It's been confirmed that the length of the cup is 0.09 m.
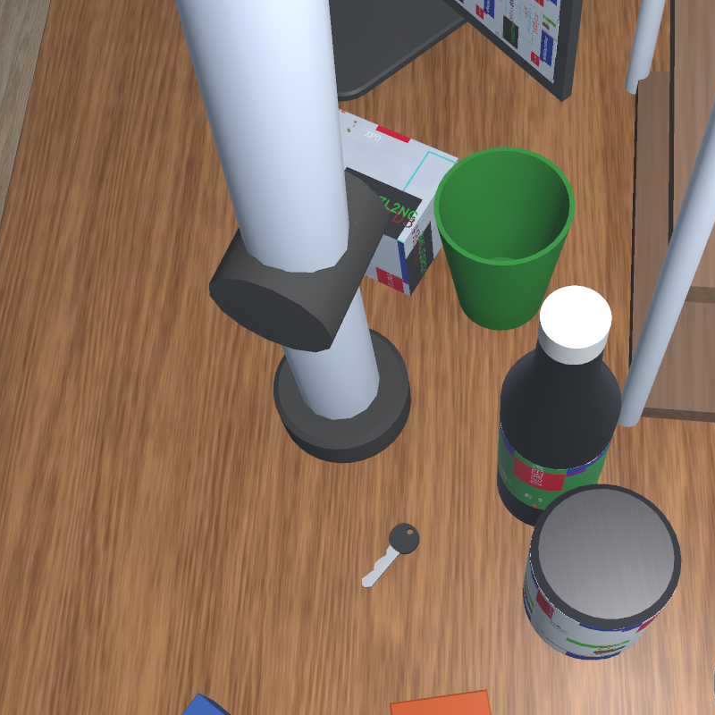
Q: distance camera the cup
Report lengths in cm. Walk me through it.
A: Physical size ≈ 9.0 cm (as stated)
Endpoints: (464, 312), (525, 149)
Size in the image = √((525 − 464)² + (312 − 149)²) = 174 px
Focal length ≈ 1050 px
Depth = focal length × physical size ÷ size in the image = 1050 × 9.0 ÷ 174 = 54.3 cm
